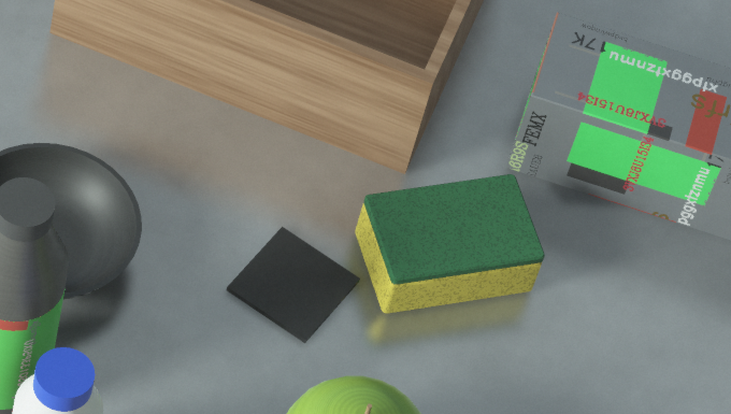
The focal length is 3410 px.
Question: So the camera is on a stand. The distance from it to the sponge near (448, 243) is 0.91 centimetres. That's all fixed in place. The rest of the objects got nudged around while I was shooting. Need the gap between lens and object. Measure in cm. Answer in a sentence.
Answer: That 0.91 centimetres doesn't fit this picture. I'd estimate 188 centimetres.

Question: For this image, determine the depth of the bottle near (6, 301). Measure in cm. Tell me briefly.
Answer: Close to 171 centimetres.

